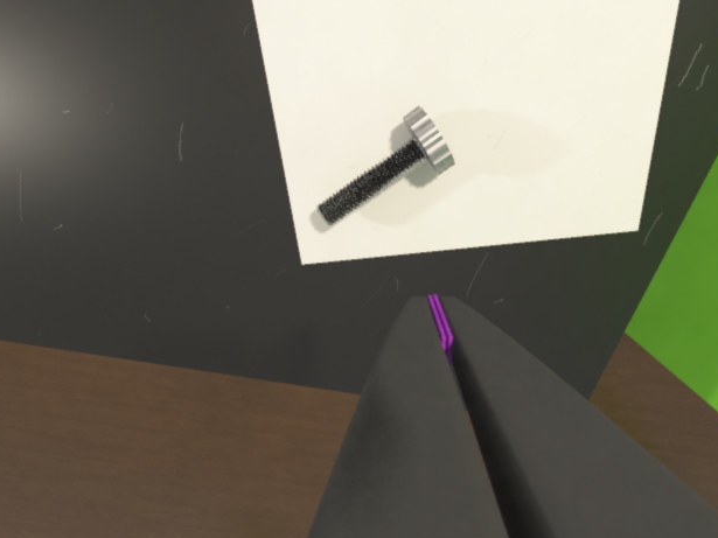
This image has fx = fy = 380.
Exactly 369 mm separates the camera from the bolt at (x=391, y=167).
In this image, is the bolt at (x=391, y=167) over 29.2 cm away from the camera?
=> Yes
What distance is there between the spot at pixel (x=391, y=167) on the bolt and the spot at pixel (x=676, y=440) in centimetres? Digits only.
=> 245.2
